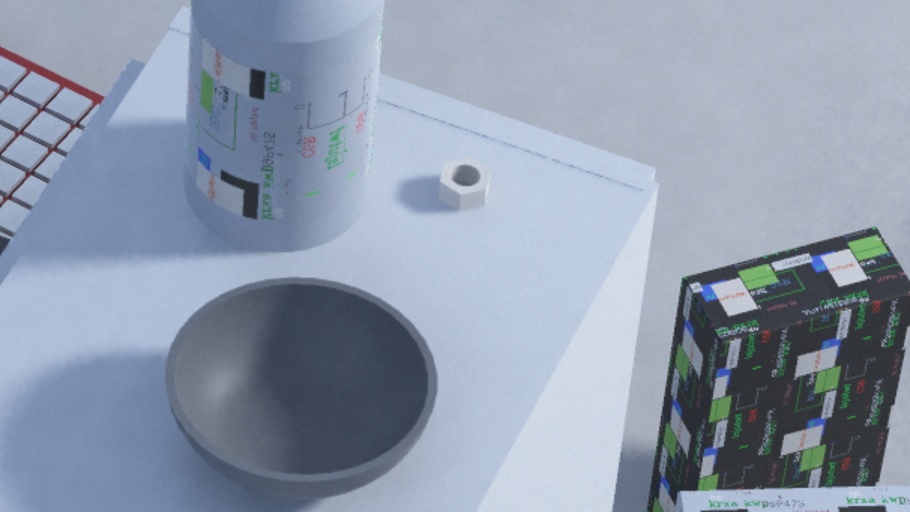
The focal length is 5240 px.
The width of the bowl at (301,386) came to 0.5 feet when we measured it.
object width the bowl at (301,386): 0.5 feet
